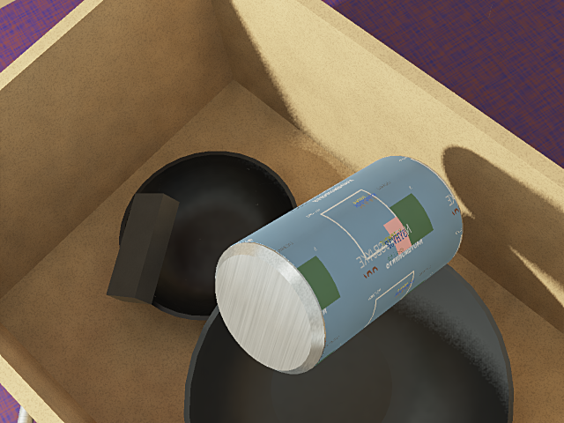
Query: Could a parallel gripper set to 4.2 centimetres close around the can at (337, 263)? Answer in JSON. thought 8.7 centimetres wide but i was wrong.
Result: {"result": false}
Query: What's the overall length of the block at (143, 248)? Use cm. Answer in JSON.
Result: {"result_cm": 7.1}
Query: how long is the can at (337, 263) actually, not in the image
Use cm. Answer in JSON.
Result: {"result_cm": 13.2}
